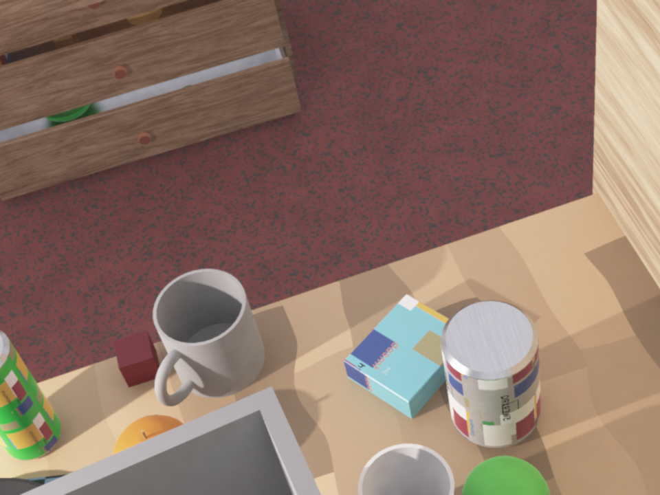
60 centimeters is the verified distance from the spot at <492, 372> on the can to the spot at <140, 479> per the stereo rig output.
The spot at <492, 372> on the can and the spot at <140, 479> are 60 centimeters apart.
